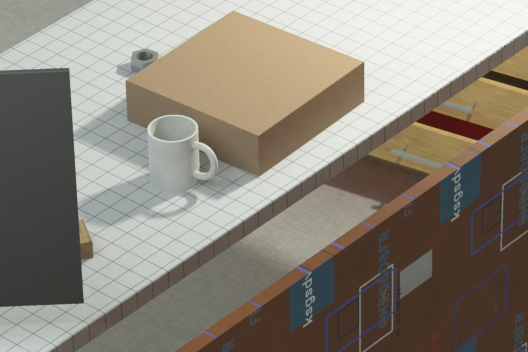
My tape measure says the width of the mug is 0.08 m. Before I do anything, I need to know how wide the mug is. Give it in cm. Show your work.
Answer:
Actual size ≈ 8.0 cm (your figure)
Answer: 8.0 cm
